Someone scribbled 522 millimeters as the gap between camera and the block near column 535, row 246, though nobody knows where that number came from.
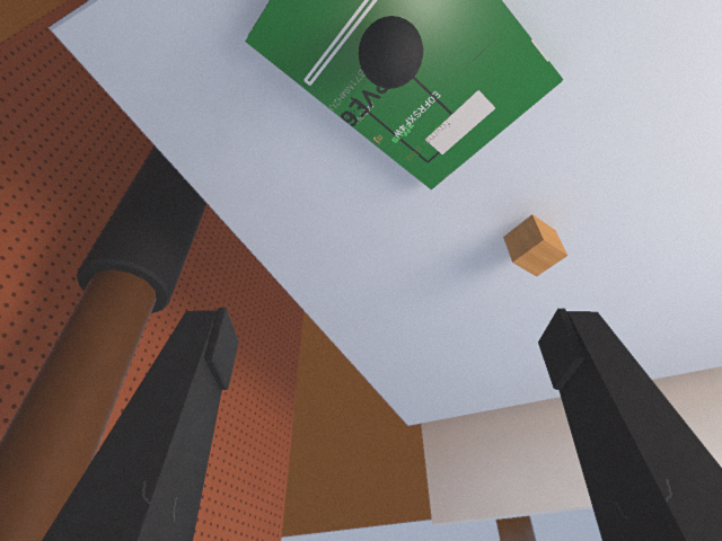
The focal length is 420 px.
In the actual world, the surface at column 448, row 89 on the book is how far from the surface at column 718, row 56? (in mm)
Around 188 millimeters.

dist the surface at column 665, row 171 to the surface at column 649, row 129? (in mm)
Around 52 millimeters.

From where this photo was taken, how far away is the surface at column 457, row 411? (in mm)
Around 706 millimeters.

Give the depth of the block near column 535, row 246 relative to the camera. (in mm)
Around 375 millimeters.

